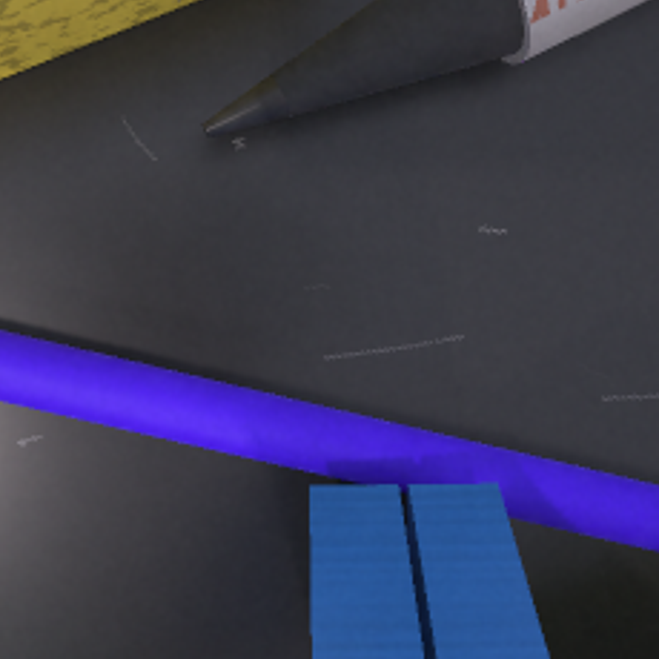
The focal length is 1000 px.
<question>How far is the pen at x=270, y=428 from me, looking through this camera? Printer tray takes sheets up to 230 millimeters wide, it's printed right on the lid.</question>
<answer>Approx. 117 millimeters.</answer>
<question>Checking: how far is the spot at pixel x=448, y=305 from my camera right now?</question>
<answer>Approx. 128 millimeters.</answer>
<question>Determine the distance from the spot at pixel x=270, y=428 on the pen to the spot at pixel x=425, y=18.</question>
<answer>Approx. 50 millimeters.</answer>
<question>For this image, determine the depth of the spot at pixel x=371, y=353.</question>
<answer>Approx. 127 millimeters.</answer>
